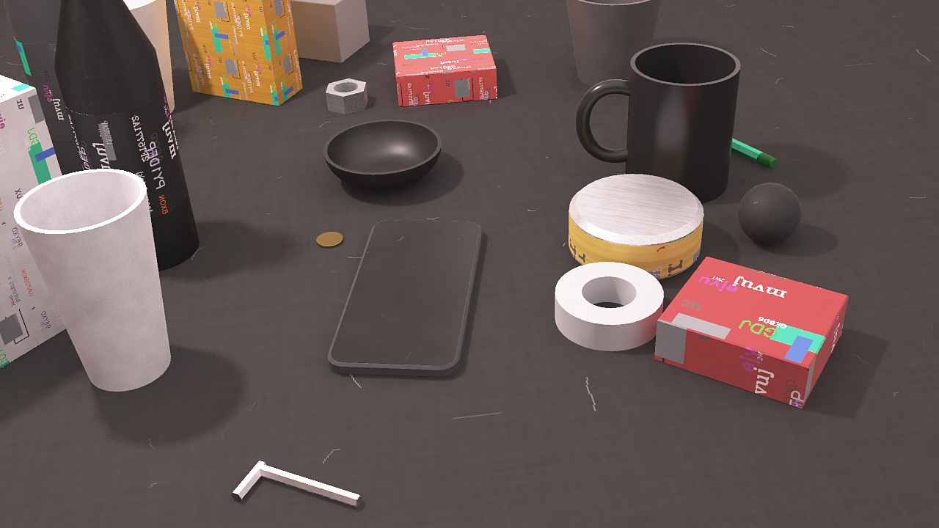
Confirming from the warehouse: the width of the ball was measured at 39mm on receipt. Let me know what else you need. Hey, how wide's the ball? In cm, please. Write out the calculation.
True size = 3.9 cm (given)
Answer: 3.9 cm
